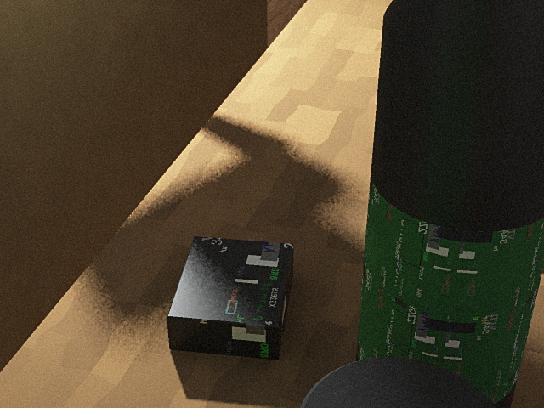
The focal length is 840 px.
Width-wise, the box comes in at 7.1 cm.
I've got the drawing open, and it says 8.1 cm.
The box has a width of 8.1 cm.
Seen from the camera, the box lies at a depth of 59.5 cm.
